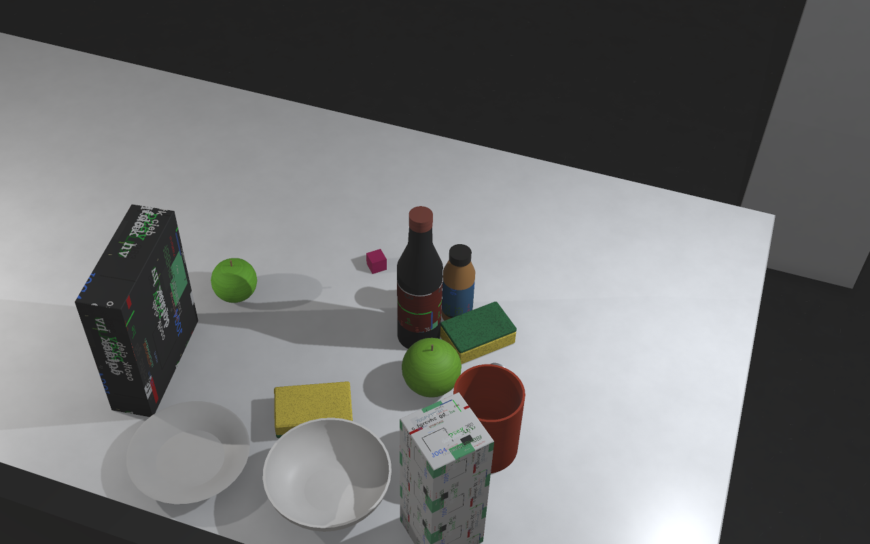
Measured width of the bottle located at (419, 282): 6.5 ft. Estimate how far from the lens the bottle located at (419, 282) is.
approx. 4.4 ft

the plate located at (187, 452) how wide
approx. 0.5 ft

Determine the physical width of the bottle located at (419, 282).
That 6.5 ft doesn't fit this picture. I'd estimate 0.2 ft.

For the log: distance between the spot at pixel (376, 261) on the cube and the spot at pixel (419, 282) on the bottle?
approx. 0.6 ft

